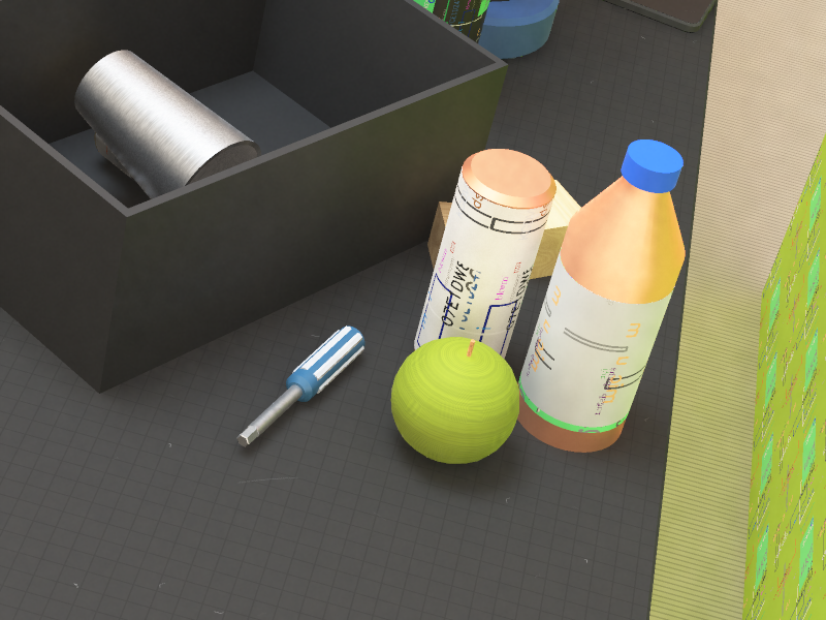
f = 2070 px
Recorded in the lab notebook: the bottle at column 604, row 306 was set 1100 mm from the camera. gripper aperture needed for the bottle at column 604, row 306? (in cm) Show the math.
Distance ≈ 110.0 cm (given)
Opposite edges: (552, 276), (663, 313)
Size in the image = √((663 − 552)² + (313 − 276)²) = 117 px
Physical size = distance × size in the image ÷ focal length = 110.0 × 117 ÷ 2070 = 6.2 cm
